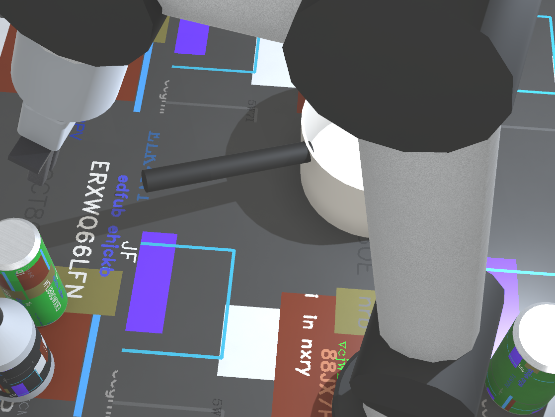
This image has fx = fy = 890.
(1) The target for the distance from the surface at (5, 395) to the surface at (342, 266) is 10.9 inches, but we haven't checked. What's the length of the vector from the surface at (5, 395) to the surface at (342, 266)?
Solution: about 14 inches
